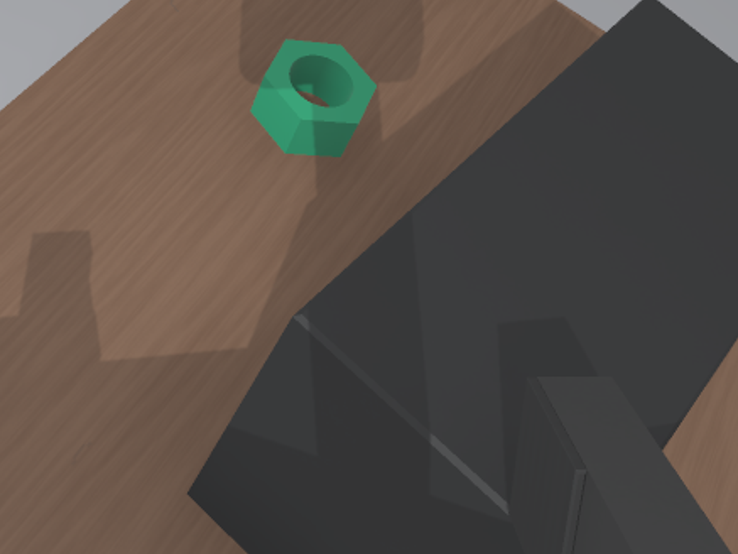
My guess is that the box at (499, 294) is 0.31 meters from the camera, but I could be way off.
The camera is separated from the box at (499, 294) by 0.16 meters.
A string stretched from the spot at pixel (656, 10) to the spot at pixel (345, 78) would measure 0.08 meters.
